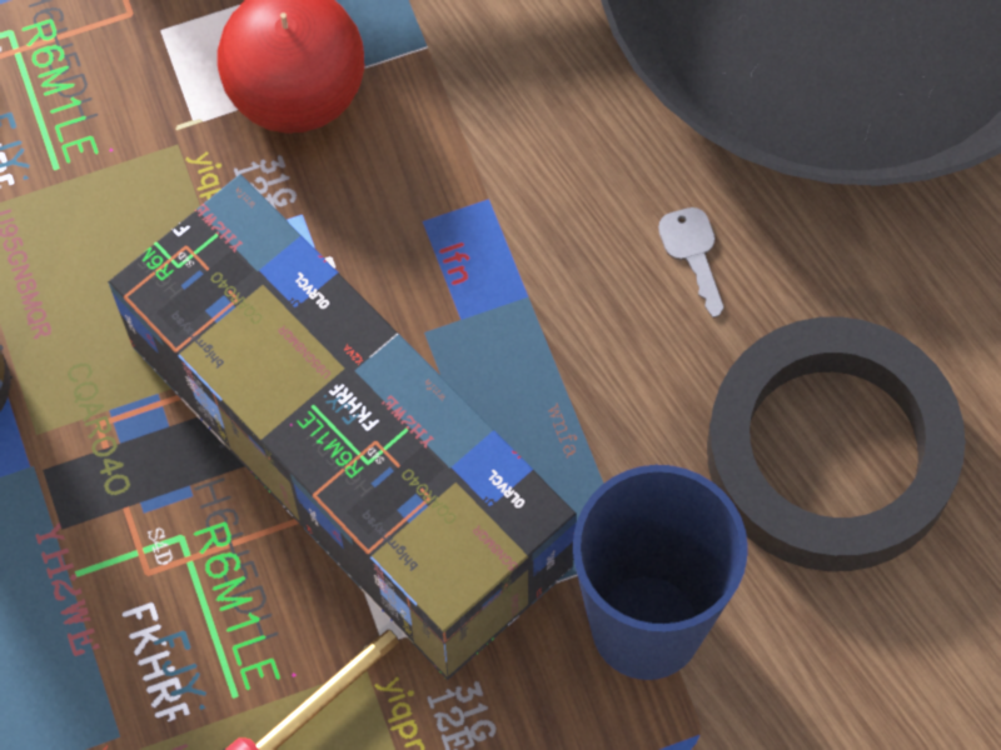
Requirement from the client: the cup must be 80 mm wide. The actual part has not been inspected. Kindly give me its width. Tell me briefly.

My estimate is 66 mm.

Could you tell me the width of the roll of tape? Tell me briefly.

Somewhere near 108 mm.

